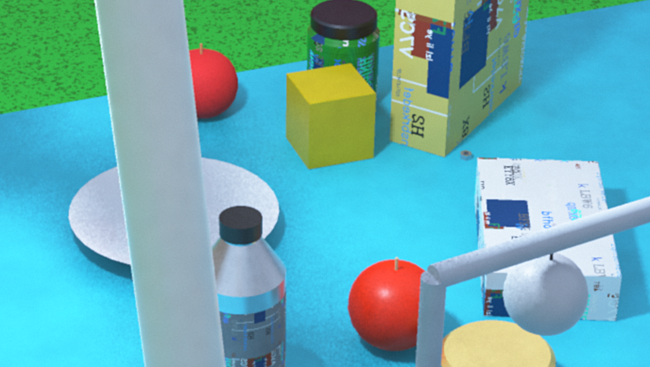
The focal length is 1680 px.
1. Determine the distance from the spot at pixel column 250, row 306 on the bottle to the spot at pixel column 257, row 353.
4.2 cm
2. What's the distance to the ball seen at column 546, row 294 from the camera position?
82.9 cm
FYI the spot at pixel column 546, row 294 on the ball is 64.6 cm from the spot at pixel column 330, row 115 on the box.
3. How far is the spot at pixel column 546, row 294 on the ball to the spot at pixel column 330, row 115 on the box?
64.6 cm
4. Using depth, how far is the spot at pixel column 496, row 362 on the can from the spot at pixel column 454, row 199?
27.3 cm
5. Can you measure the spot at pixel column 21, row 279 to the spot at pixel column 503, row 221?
38 cm
